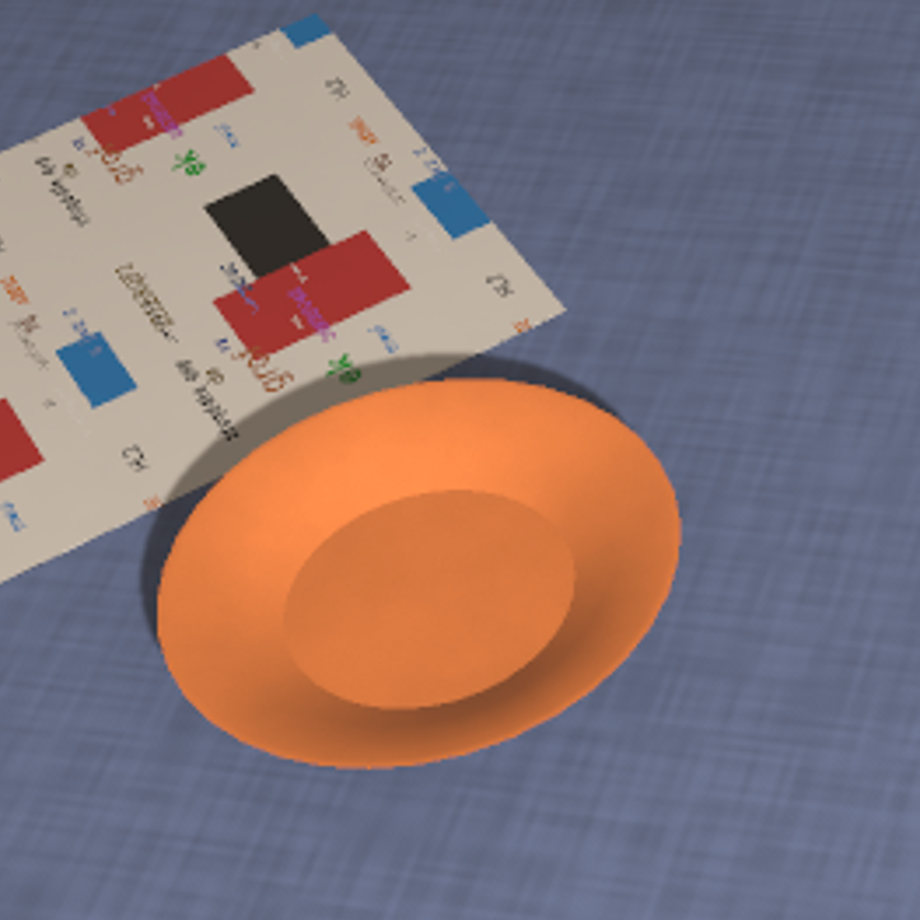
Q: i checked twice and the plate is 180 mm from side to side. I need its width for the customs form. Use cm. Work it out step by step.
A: Real size ≈ 18.0 cm (given)
So the width is 18.0 cm.
